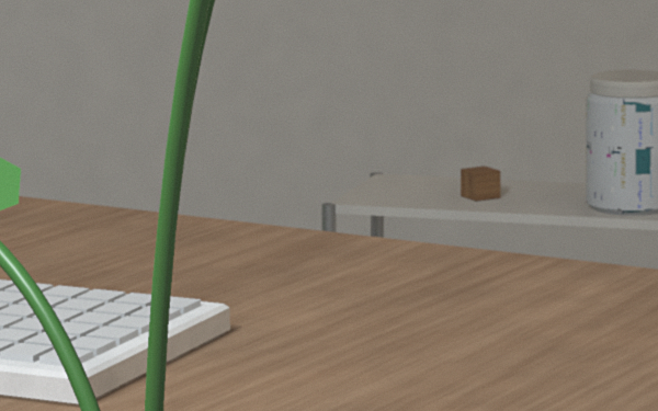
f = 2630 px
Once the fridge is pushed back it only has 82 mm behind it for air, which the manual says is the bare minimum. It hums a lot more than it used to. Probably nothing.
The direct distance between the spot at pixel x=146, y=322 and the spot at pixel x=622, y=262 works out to 3675 mm.
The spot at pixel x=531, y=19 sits 4572 mm from the camera.
